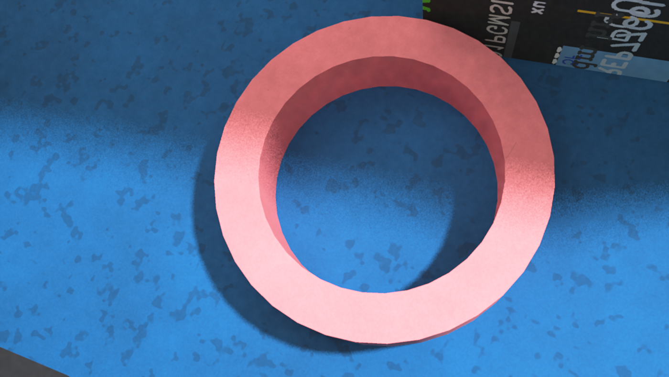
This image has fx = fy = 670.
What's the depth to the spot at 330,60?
21.8 cm
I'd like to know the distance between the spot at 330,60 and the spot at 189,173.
6.6 cm
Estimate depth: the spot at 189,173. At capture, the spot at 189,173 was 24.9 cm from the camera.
24.9 cm
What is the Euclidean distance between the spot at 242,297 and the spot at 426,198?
7.3 cm
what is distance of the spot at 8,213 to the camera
25.5 cm
